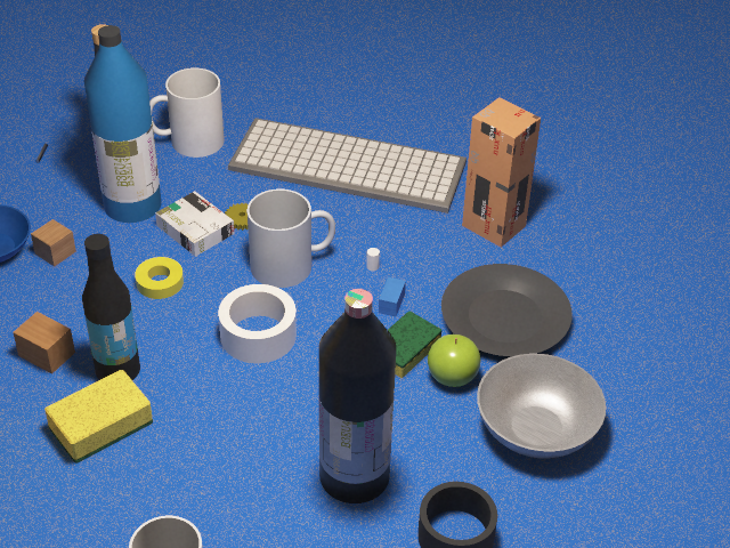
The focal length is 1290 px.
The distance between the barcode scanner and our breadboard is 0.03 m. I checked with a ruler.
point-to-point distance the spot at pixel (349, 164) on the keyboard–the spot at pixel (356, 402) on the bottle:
0.66 m
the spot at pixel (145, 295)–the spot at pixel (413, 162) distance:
0.49 m
